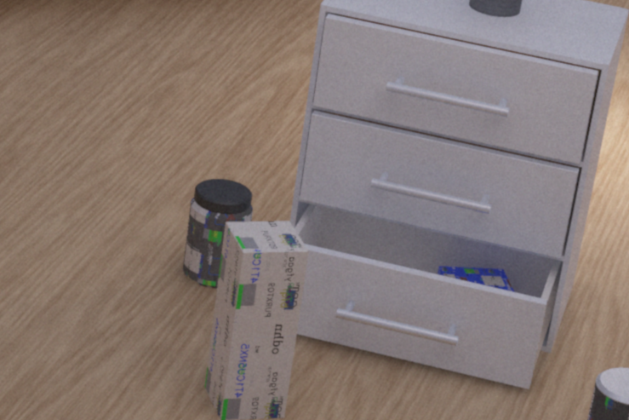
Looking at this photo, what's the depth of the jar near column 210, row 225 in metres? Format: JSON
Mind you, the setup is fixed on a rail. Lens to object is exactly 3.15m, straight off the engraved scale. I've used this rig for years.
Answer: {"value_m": 3.15}
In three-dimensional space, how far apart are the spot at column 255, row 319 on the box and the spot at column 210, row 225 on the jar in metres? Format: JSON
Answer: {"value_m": 0.36}
